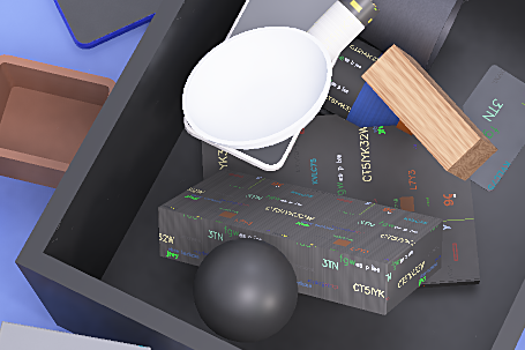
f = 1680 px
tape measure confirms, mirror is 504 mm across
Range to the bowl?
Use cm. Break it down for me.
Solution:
Physical size ≈ 10.2 cm
Edges: (188, 123), (328, 53)
Apparent size = sqrt((328 - 188)^2 + (123 - 53)^2) = 157 px
Distance = focal length * physical size / apparent size = 1680 * 10.2 / 157 = 109.1 cm
